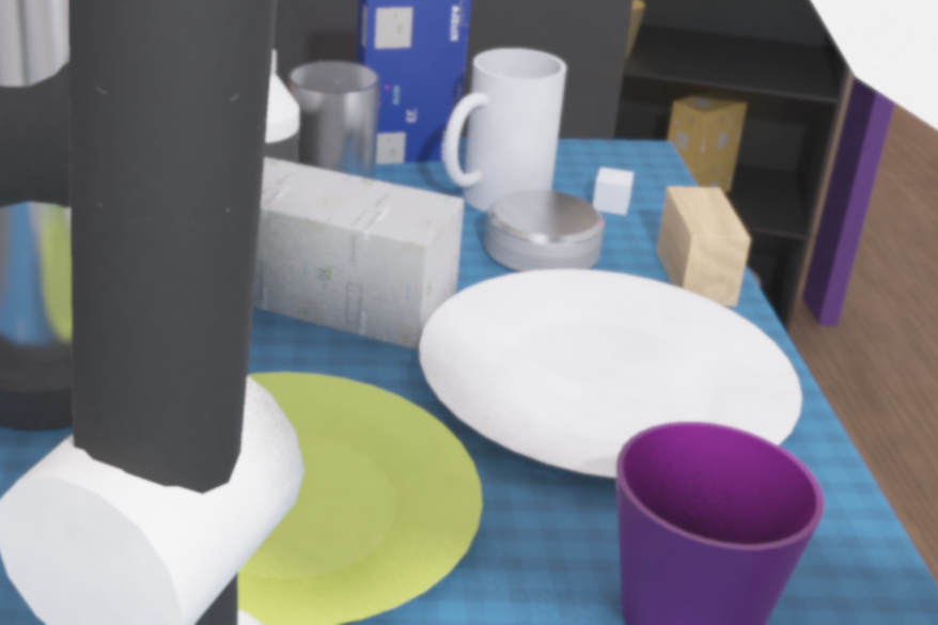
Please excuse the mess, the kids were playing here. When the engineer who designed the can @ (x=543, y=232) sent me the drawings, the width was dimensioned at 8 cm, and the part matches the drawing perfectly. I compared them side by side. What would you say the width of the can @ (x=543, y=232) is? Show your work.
Physical span = 8.0 cm (your figure)
So the width is 8.0 cm.
